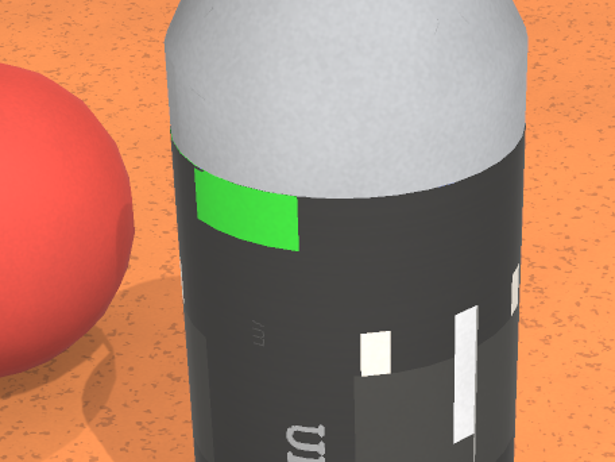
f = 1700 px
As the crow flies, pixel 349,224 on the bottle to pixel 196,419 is 2.1 inches.
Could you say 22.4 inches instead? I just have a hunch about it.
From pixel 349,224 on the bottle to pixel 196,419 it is 2.1 inches.
